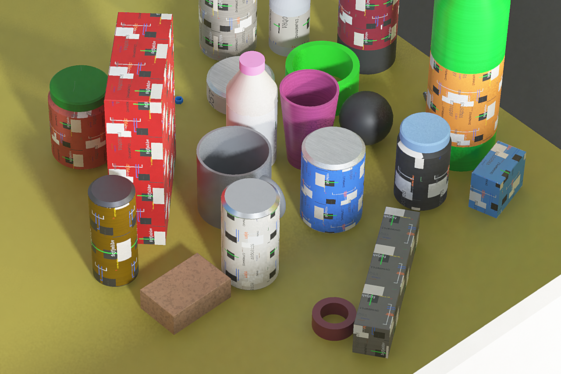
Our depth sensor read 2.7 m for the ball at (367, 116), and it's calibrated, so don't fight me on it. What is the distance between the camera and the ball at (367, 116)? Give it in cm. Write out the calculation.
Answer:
Distance from the camera = 270.0 cm (as stated)
There's nothing to calculate: the depth is 270.0 cm.
